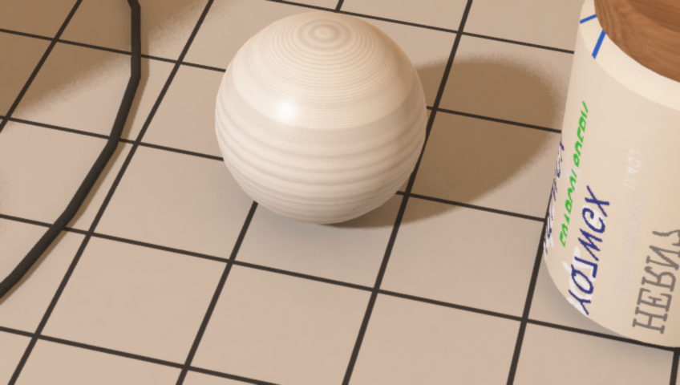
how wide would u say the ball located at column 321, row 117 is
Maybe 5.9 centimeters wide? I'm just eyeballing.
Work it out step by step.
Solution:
Depth ~ 53.9 cm
Edge pixels: (216, 117), (426, 117)
Apparent span = 426 - 216 = 210 px
Focal length ~ 1740 px
True span = depth * apparent span / focal length = 53.9 * 210 / 1740 = 6.5 cm
